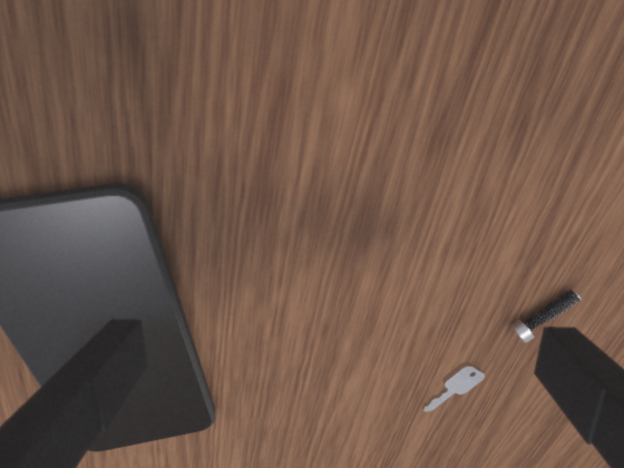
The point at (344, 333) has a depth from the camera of 0.21m.
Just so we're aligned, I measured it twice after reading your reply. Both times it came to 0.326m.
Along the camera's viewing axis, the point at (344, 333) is 0.326m out.
